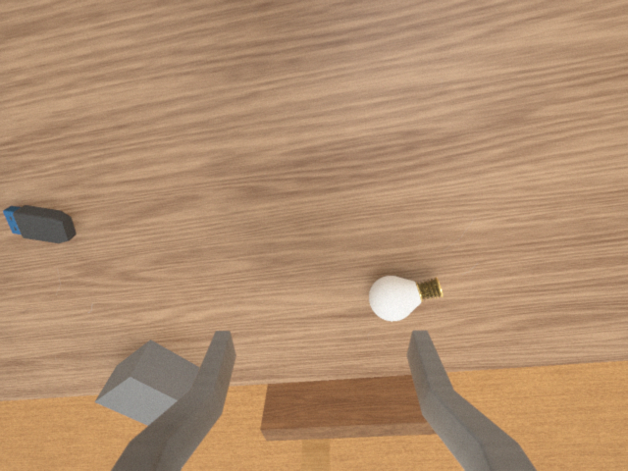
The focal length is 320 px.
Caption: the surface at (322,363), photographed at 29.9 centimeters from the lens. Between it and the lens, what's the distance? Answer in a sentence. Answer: The surface at (322,363) is at a depth of 29.9 centimeters.
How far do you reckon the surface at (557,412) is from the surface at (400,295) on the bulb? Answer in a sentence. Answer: A straight line from the surface at (400,295) on the bulb to the surface at (557,412) would be 281.2 centimeters long.
